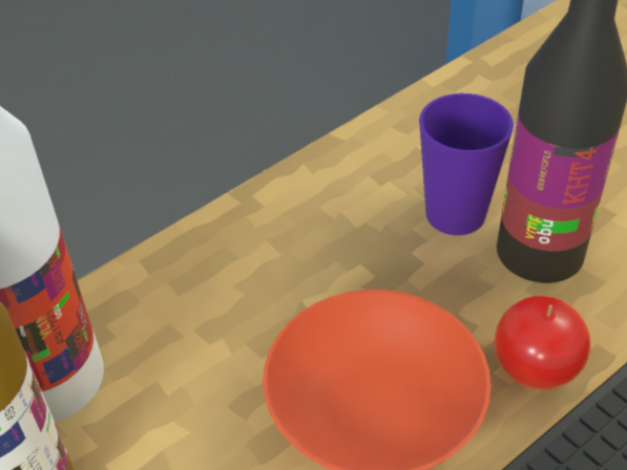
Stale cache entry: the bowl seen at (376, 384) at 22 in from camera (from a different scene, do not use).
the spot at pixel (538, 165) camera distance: 27.6 in
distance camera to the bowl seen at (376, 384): 28.2 in
